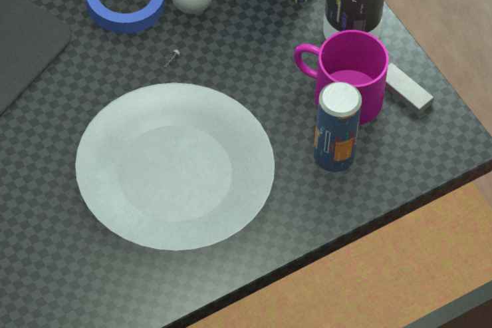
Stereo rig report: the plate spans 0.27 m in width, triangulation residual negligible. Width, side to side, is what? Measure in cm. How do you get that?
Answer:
Actual size = 27.0 cm (from the question)
So the width is 27.0 cm.
